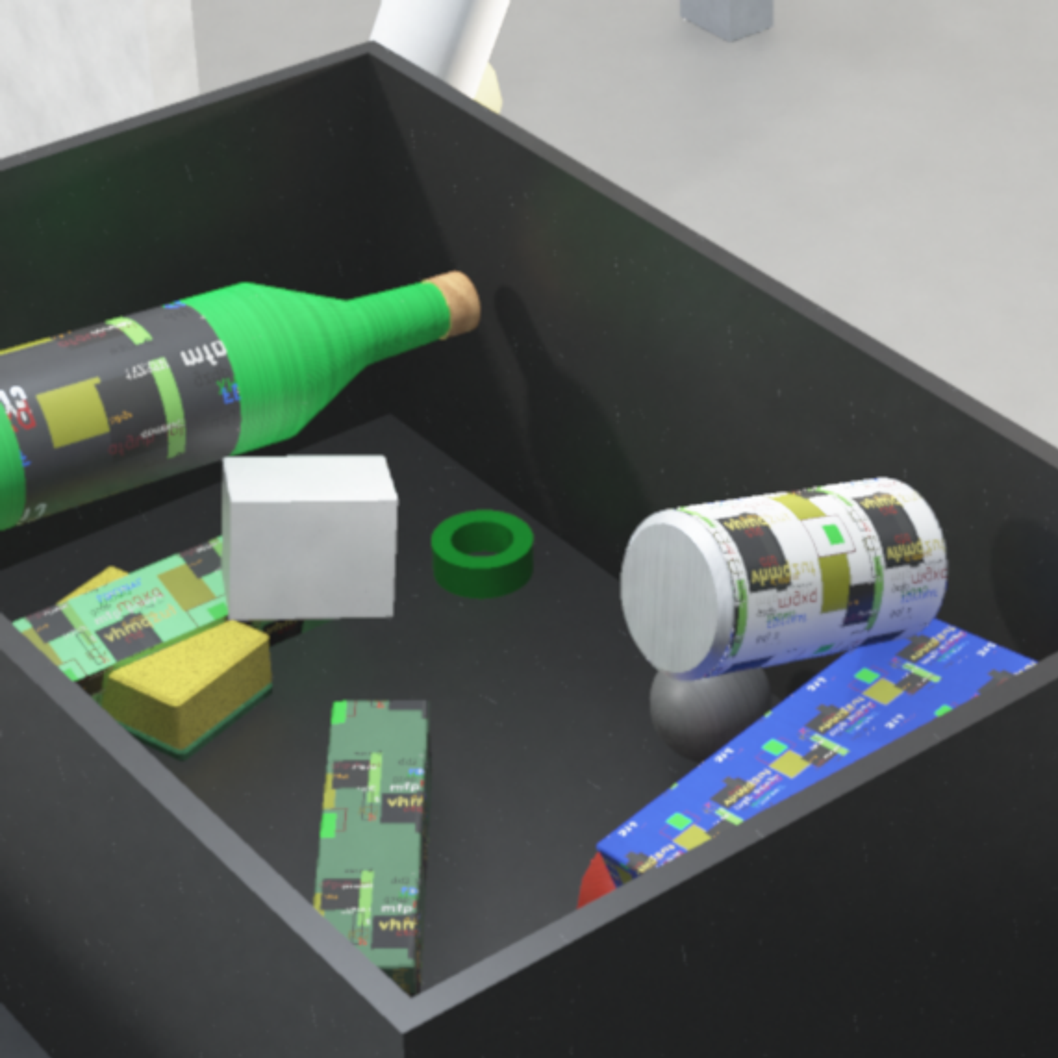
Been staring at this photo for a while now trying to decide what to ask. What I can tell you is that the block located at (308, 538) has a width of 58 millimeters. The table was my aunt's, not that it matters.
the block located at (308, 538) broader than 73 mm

no

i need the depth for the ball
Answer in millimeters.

980 mm

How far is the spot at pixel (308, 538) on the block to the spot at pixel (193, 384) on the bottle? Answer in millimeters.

64 mm

